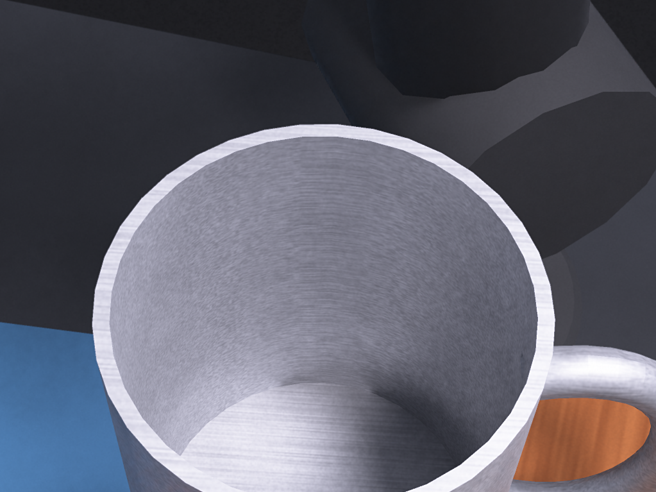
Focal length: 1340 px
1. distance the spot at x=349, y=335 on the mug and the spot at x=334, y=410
roughly 1.1 inches
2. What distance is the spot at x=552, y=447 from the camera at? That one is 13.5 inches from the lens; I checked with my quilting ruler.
13.5 inches
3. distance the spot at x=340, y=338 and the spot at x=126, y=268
roughly 3.5 inches
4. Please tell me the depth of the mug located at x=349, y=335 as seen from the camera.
roughly 12.8 inches
